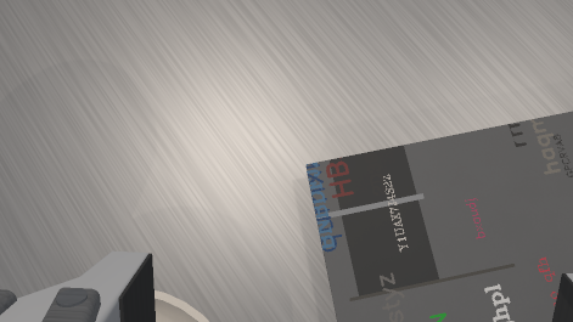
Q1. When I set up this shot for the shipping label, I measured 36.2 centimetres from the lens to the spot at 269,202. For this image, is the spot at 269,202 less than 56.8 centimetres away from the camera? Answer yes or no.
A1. yes

